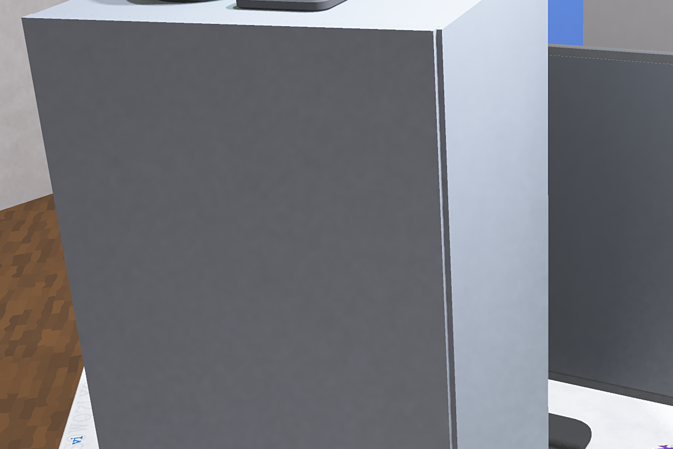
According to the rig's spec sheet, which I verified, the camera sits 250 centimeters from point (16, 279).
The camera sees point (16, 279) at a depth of 250 centimeters.
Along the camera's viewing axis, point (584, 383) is 87.9 centimeters out.
